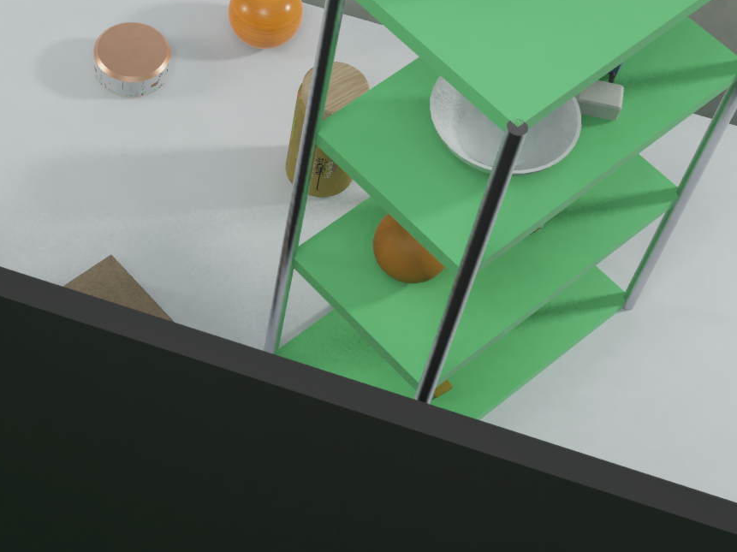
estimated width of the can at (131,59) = 0.08 meters
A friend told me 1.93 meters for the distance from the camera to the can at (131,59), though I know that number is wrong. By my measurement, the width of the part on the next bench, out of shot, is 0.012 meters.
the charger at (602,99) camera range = 1.4 meters
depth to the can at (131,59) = 1.89 meters
